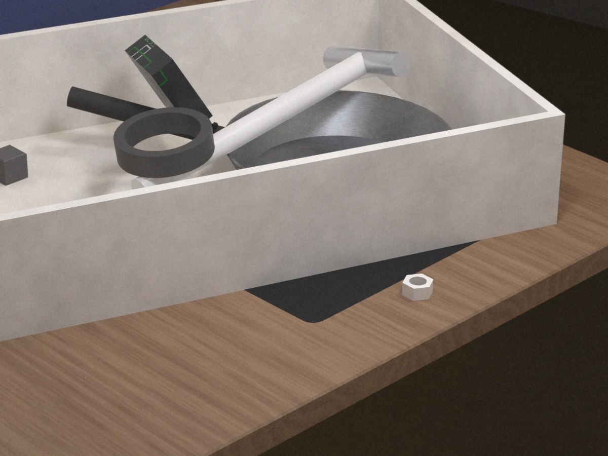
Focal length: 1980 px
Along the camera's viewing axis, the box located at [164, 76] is 6.5 ft out.
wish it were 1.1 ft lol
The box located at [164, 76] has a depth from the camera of 6.5 ft.
